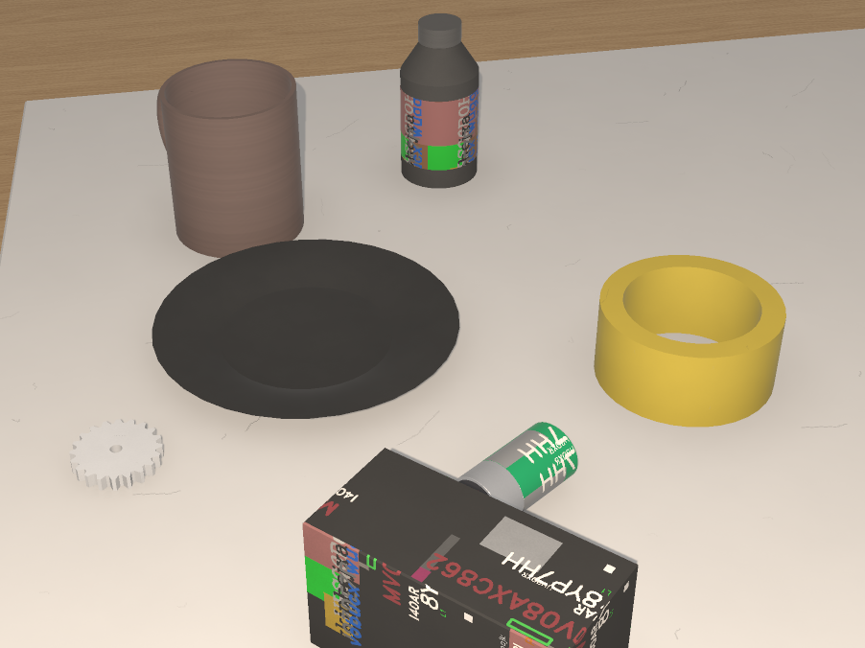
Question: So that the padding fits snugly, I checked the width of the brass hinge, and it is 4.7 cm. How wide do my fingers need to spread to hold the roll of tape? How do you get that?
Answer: Depth ≈ 76.9 cm
Endpoints: (597, 330), (780, 351)
Apparent size = √((780 − 597)² + (351 − 330)²) = 184 px
Focal length ≈ 1390 px
True size = depth × apparent size / focal length = 76.9 × 184 / 1390 = 10.2 cm
